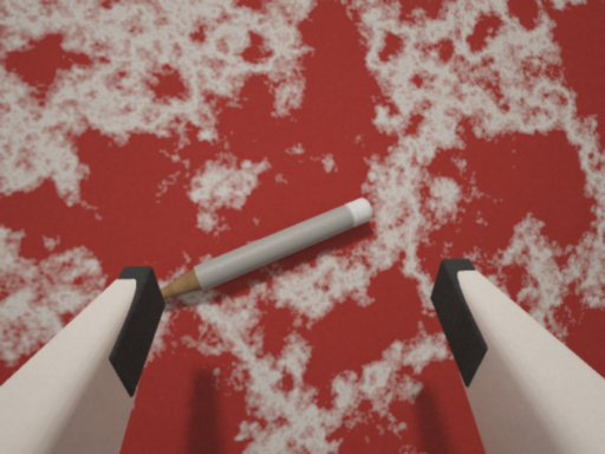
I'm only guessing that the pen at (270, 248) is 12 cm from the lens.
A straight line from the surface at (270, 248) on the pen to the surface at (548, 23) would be 18.7 cm long.
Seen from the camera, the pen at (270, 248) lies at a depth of 14.2 cm.
